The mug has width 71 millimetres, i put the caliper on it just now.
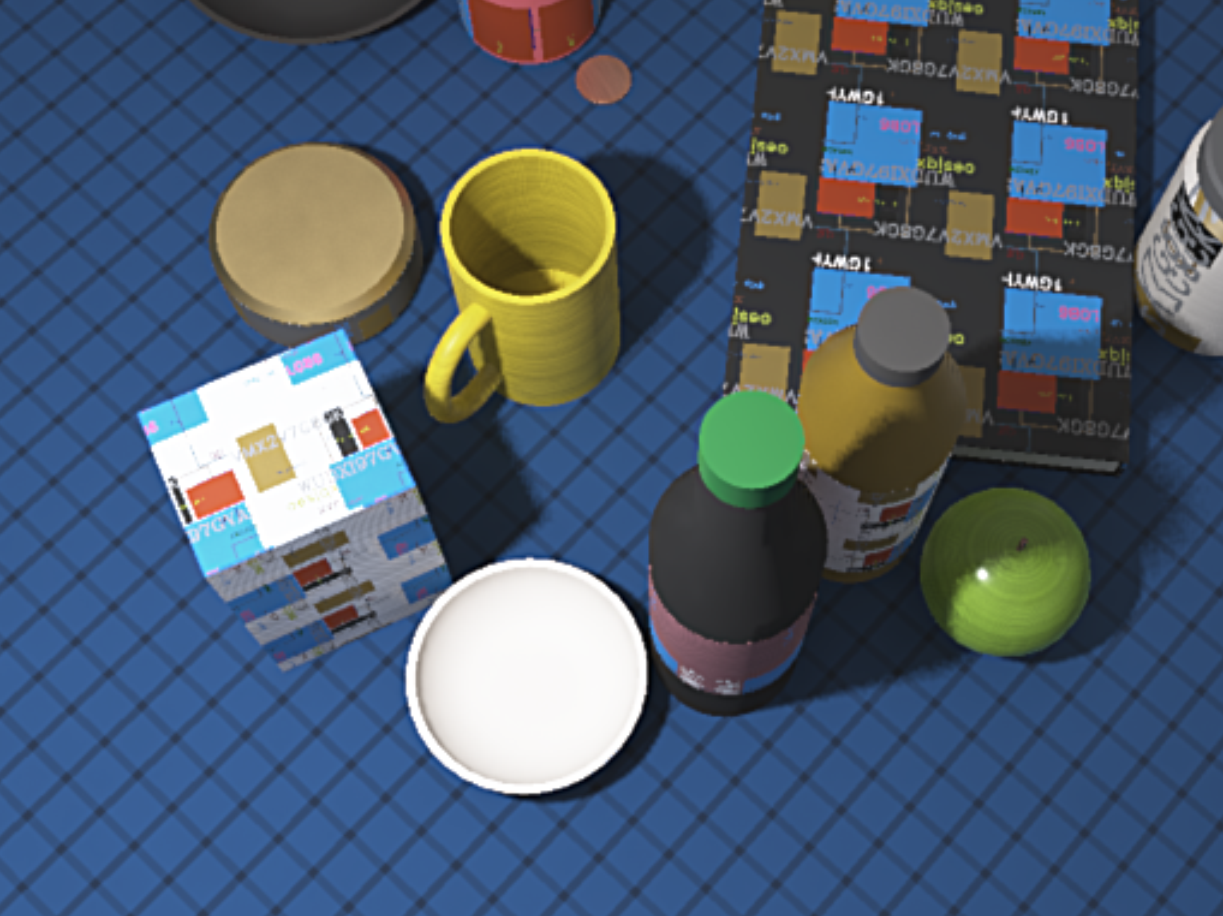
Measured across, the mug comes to 71 millimetres.
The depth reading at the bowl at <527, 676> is 824 millimetres.
